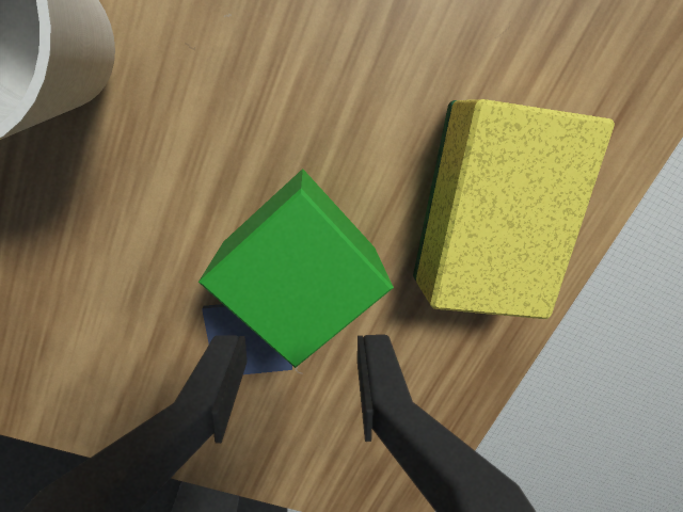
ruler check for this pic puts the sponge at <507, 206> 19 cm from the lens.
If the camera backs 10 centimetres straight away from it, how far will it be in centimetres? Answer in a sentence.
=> That comes to 29 centimetres.
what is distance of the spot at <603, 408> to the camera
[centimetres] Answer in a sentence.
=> That's 121.6 centimetres.
